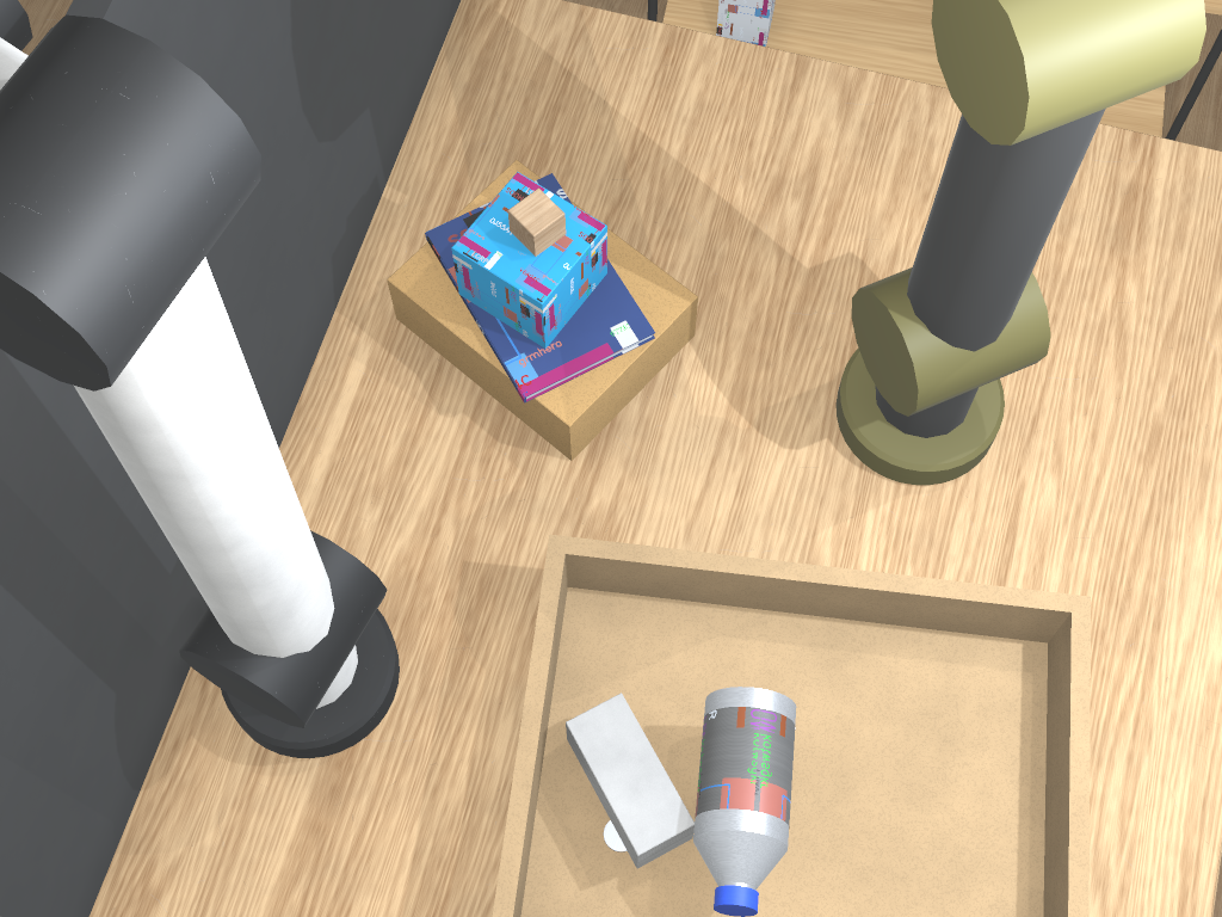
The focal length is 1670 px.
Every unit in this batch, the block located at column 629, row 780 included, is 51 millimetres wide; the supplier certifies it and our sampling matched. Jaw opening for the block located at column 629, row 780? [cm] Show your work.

Real size ≈ 5.1 cm (from the question)
No estimate is needed, so the answer is 5.1 cm.
